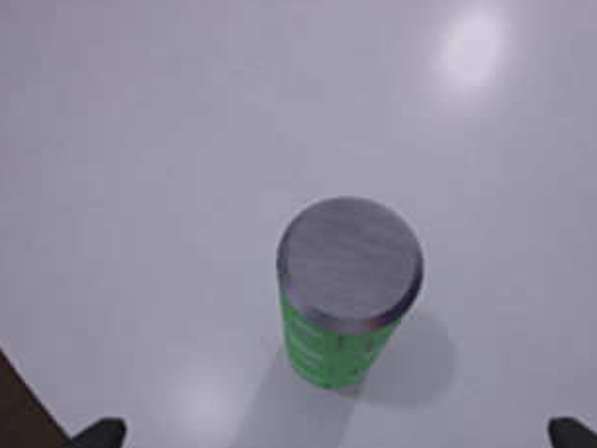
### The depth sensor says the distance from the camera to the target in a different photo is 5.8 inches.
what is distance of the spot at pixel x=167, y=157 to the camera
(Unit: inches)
~14 inches

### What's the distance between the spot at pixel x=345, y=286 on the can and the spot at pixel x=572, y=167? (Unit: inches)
~10.9 inches

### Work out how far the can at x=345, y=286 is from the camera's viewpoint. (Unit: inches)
~6.7 inches

